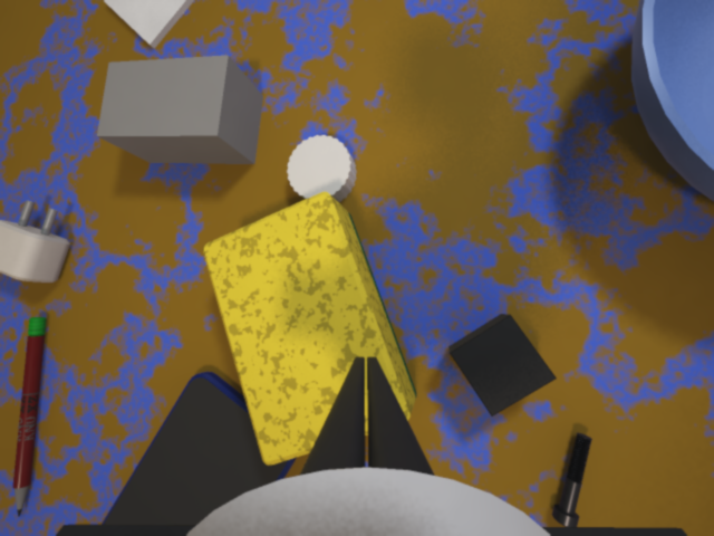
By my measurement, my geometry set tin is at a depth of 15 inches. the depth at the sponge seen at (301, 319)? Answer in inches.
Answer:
approx. 6.1 inches
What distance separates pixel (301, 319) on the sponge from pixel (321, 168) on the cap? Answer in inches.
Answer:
approx. 3.1 inches
